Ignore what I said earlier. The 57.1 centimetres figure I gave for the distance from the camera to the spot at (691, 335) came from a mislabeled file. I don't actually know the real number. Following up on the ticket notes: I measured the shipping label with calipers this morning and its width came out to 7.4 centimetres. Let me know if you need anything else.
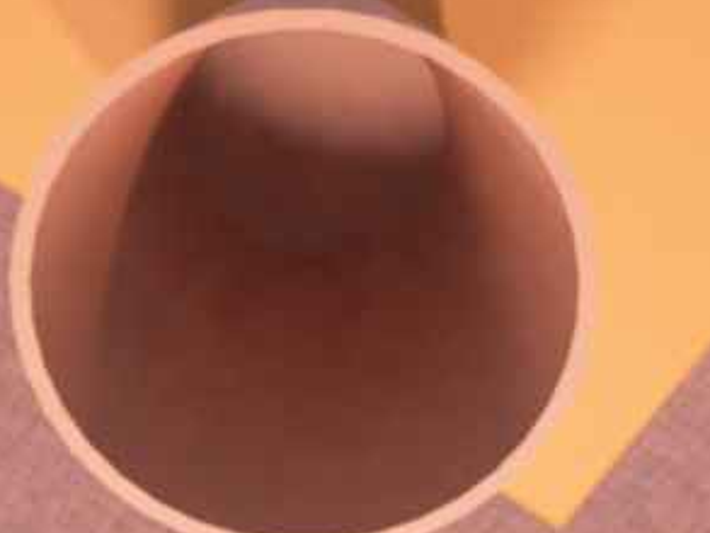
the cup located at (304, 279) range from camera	32.7 centimetres
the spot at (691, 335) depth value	35.1 centimetres
